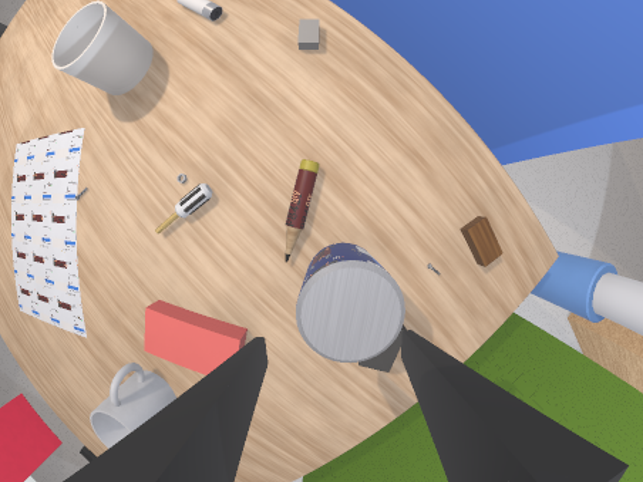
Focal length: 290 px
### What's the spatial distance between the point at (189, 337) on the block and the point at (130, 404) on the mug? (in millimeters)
118 millimeters

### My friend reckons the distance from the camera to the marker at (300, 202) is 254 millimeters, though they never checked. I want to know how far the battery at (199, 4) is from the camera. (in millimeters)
241 millimeters

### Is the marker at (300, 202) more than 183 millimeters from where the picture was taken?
Yes

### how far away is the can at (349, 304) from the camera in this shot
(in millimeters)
182 millimeters

